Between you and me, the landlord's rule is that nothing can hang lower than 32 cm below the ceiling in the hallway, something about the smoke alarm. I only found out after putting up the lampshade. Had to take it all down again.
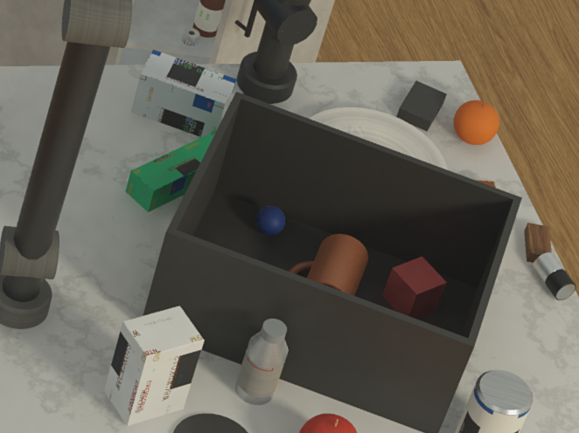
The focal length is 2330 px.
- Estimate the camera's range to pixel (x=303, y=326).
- Somewhere near 287 cm.
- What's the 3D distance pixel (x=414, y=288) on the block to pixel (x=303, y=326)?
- Estimated: 22 cm.
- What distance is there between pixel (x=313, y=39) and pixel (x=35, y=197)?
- Roughly 172 cm.
